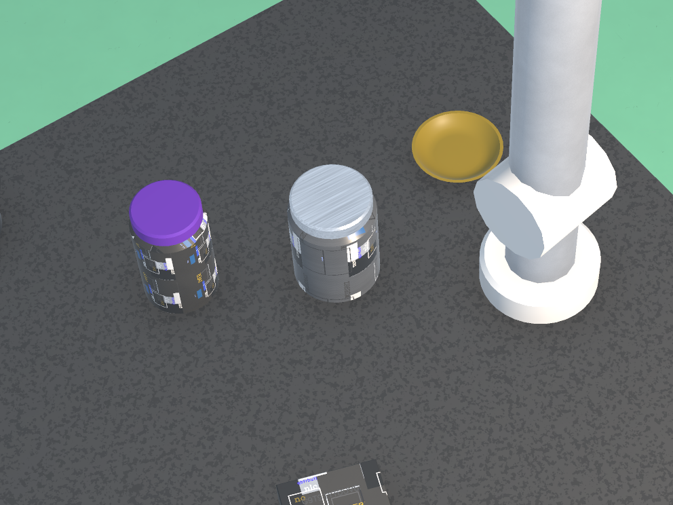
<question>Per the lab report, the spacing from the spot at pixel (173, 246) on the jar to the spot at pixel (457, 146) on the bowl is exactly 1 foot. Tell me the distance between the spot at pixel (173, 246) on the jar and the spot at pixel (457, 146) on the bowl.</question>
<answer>1 foot</answer>
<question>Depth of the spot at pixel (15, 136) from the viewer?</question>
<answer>approximately 8 feet</answer>
